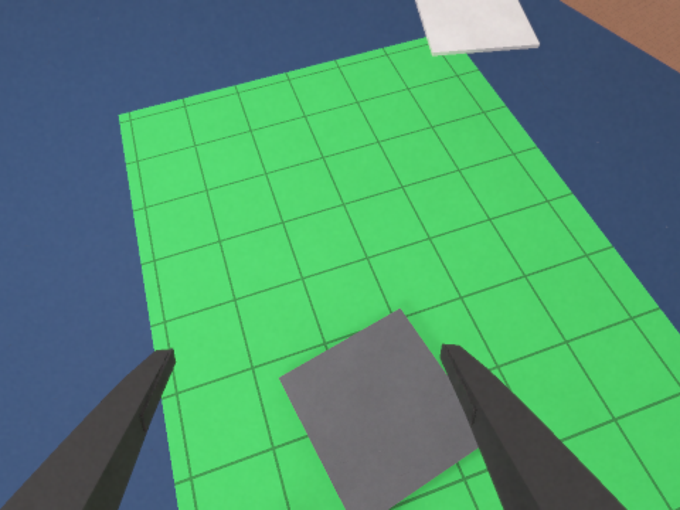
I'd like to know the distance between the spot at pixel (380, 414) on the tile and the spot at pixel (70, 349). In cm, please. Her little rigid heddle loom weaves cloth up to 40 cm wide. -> 21.8 cm
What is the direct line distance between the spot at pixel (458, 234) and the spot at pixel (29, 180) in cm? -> 36.6 cm
